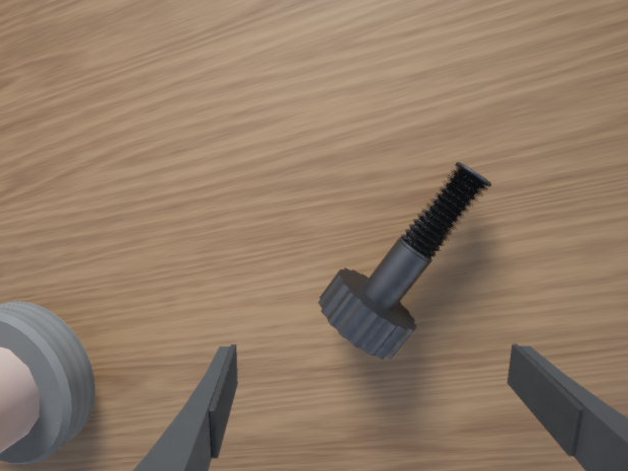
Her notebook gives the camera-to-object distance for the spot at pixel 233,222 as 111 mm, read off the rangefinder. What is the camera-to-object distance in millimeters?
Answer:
111 mm.
